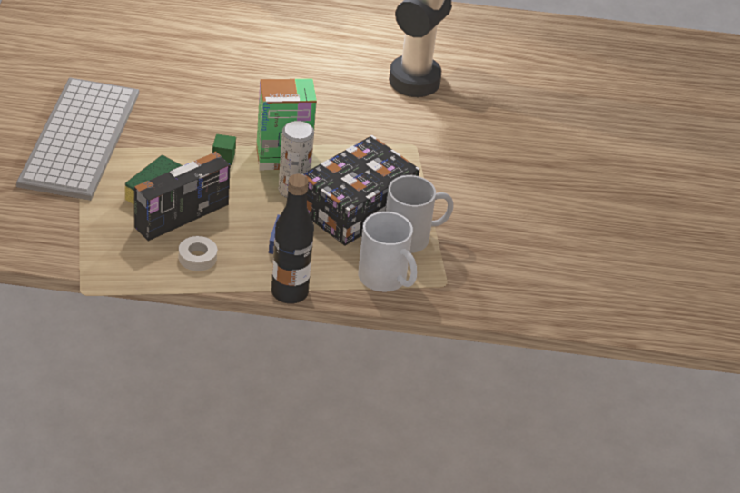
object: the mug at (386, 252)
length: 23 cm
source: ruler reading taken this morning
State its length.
23 cm.
